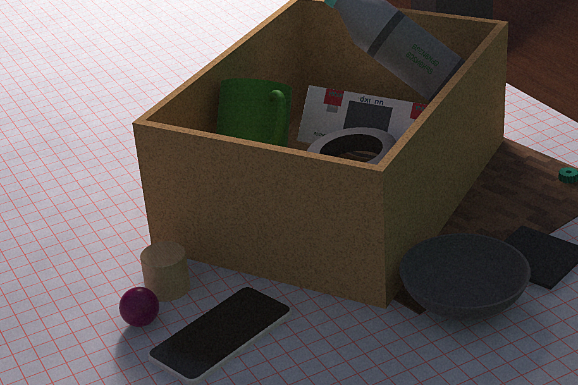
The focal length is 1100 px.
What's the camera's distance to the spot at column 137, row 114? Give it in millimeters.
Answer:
1614
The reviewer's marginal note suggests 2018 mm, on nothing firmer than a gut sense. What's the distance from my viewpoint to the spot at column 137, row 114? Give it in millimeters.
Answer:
1614
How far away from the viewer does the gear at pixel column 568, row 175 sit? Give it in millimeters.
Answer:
1362
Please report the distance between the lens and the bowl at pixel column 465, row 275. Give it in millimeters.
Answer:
1205
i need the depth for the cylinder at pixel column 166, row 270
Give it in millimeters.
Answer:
1190
